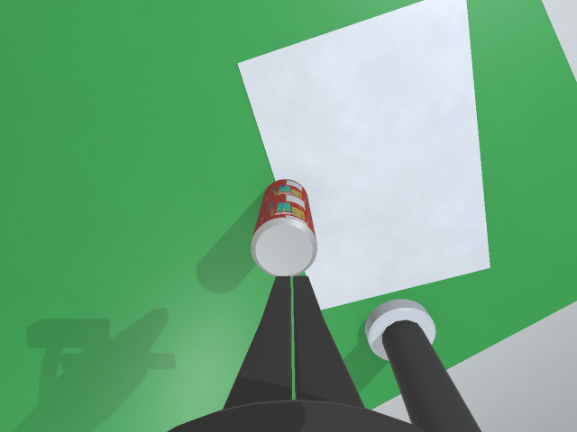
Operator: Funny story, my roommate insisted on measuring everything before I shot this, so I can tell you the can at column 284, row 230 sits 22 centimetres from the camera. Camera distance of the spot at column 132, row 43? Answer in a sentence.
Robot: The camera depth at the spot at column 132, row 43 is 29 centimetres.
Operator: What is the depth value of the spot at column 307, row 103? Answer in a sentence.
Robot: The camera depth at the spot at column 307, row 103 is 31 centimetres.
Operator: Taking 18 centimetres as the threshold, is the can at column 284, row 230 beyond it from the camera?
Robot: Yes
